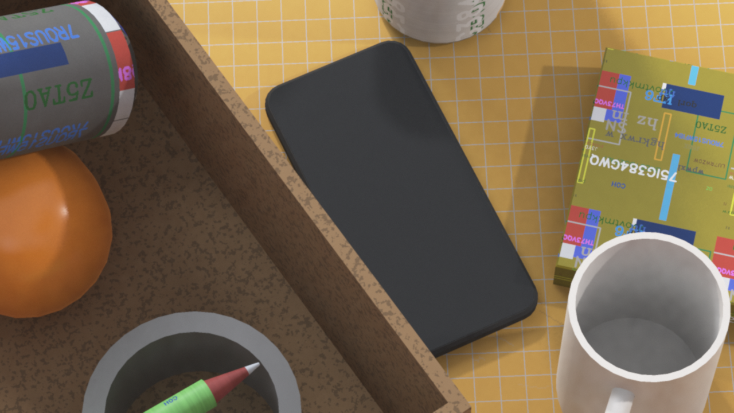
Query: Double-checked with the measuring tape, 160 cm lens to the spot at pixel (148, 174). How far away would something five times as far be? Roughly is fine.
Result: It works out to 800 cm.
